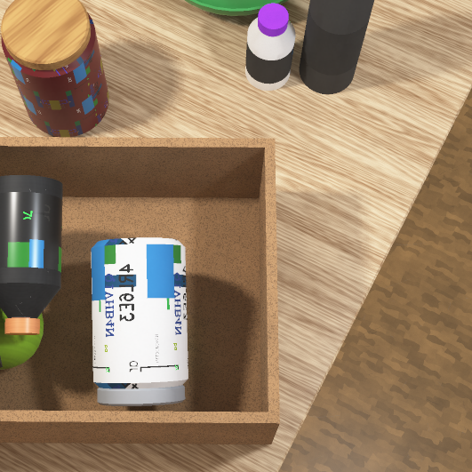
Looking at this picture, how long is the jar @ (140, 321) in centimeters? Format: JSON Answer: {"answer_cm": 14.4}
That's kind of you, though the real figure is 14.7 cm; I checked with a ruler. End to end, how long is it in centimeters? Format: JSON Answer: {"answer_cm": 14.7}
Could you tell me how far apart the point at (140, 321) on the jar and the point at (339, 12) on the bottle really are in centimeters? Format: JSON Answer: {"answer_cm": 35}
